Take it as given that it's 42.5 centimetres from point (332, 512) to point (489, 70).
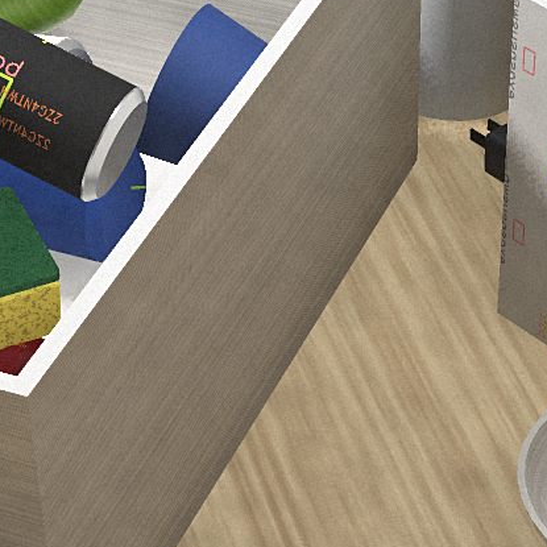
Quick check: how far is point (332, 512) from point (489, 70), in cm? 42.5 centimetres
